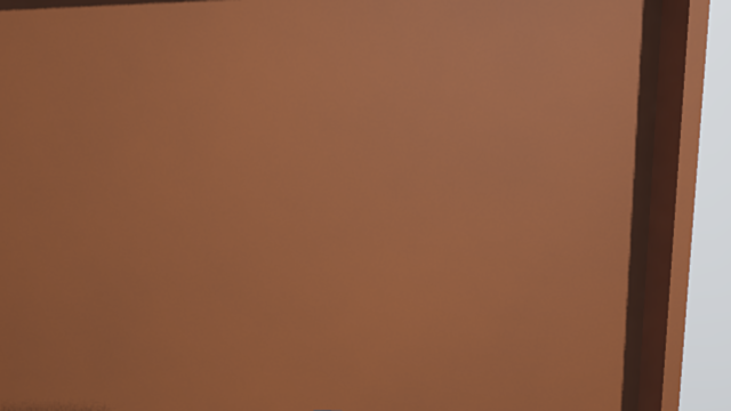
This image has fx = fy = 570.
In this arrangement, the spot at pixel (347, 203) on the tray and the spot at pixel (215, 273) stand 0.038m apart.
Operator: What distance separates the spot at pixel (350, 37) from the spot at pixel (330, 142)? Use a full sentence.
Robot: The 3D distance between the spot at pixel (350, 37) and the spot at pixel (330, 142) comes to 0.025m.
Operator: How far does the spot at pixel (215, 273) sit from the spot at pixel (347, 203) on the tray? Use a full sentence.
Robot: The segment joining the spot at pixel (347, 203) on the tray and the spot at pixel (215, 273) has a length of 0.038m.
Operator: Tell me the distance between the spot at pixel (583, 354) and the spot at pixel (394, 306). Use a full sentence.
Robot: From the spot at pixel (583, 354) to the spot at pixel (394, 306) it is 0.05m.
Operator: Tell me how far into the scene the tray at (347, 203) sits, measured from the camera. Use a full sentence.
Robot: The distance between the lens and the tray at (347, 203) is 0.14m.
